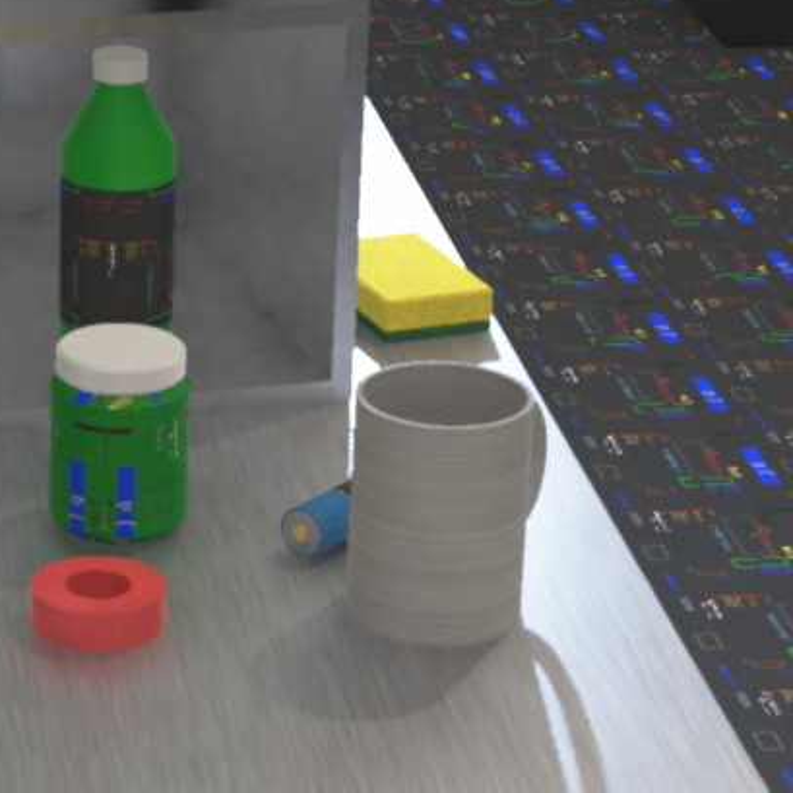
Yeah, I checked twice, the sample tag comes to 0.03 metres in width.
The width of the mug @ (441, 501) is 0.09 metres.
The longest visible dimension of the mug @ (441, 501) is 0.14 metres.
